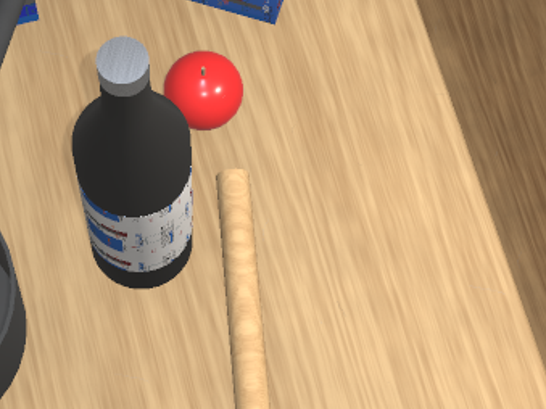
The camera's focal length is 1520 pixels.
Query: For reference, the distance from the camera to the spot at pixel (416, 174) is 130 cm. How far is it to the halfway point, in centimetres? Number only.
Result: 65
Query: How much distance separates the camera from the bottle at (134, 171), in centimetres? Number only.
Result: 104.1
